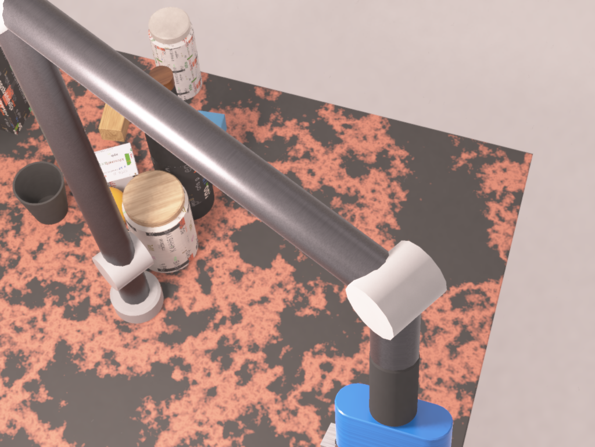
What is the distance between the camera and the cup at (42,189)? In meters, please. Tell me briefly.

Around 1.448 meters.

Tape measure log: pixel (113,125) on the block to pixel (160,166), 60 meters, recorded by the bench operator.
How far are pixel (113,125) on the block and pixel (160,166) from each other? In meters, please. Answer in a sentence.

60 meters can't be right. It looks like about 0.205 meters.

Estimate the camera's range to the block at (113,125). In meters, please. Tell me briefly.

Roughly 1.488 meters.

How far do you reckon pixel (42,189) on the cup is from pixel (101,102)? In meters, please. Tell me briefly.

About 0.187 meters apart.

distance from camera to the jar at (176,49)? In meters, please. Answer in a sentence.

I'd estimate 1.431 meters.

